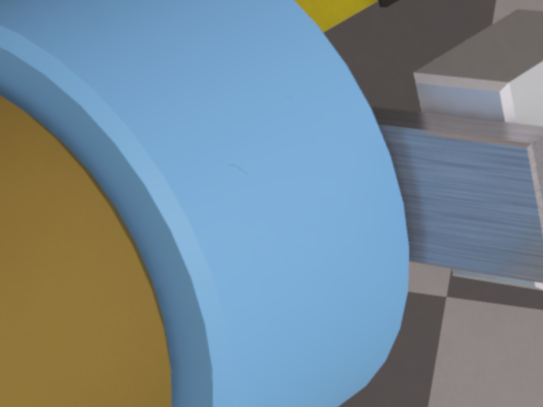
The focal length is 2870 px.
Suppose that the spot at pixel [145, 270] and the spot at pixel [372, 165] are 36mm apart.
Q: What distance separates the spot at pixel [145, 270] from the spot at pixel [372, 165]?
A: I get 36mm.
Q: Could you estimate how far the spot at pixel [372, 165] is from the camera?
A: That's 369mm.
